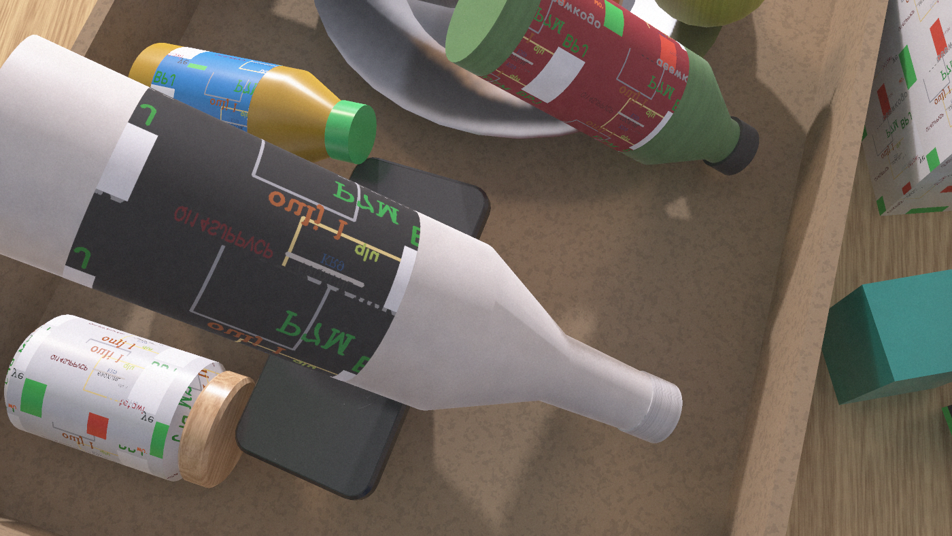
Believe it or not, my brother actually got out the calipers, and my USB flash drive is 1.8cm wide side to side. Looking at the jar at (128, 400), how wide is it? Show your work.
Distance from the camera ≈ 40.5 cm
Endpoints: (109, 459), (148, 340)
Apparent span = √((148 - 109)² + (459 - 340)²) = 125 px
Focal length ≈ 840 px
Real span = distance from the camera · apparent span / focal length = 40.5 · 125 / 840 = 6.0 cm
